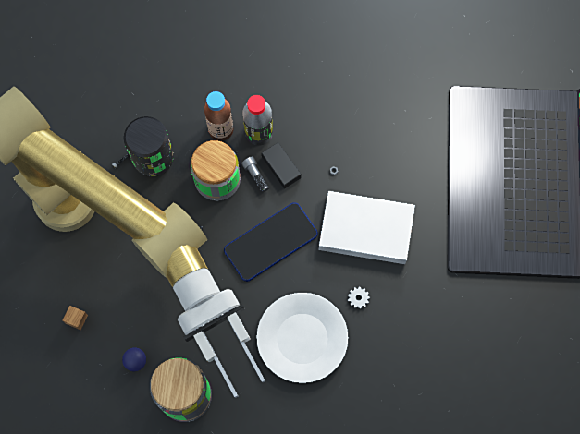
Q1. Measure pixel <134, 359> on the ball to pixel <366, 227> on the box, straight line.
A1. 0.45 m

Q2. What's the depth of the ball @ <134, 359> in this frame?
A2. 1.83 m

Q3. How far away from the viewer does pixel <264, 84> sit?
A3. 2.01 m

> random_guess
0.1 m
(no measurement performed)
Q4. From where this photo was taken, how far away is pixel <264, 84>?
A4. 2.01 m

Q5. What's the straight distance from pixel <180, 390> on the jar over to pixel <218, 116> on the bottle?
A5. 0.47 m

